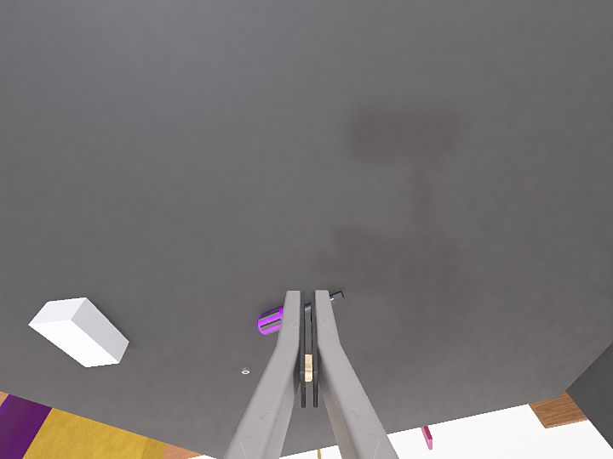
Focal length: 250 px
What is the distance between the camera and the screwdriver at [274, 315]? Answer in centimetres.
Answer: 27.3 cm
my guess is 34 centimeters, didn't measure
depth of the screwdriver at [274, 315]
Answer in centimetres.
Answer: 27.3 cm
